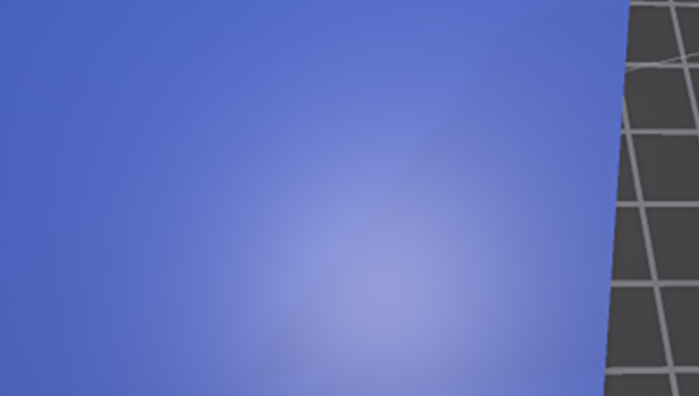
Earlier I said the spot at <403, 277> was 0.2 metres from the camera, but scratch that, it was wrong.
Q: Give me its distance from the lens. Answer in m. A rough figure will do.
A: 0.18 metres
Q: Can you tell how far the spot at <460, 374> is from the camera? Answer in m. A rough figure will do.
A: 0.17 metres
